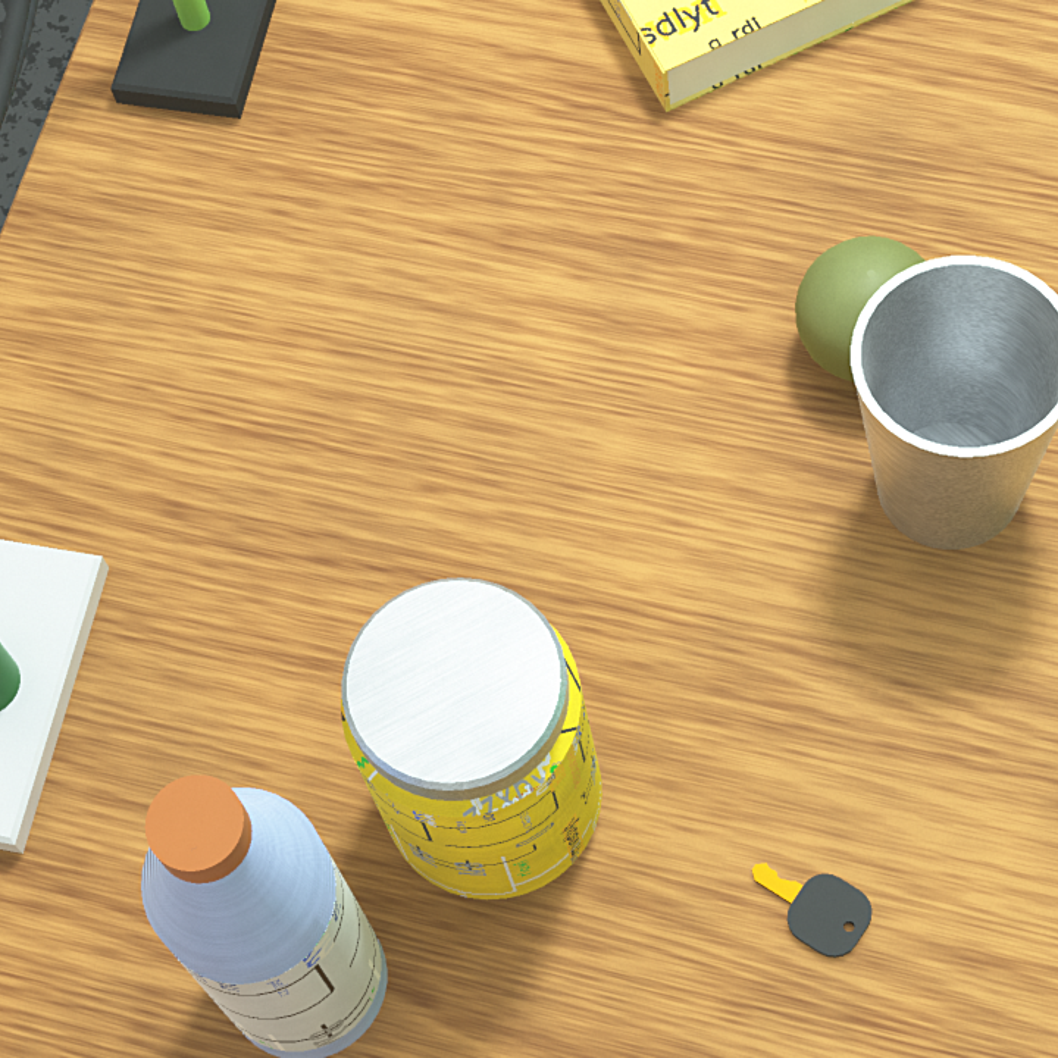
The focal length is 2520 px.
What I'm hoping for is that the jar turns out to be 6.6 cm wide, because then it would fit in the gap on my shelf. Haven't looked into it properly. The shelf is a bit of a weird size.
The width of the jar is 7.9 cm.
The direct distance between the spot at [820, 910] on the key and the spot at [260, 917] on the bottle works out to 22.9 cm.
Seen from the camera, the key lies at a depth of 90.4 cm.
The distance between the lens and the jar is 81.9 cm.
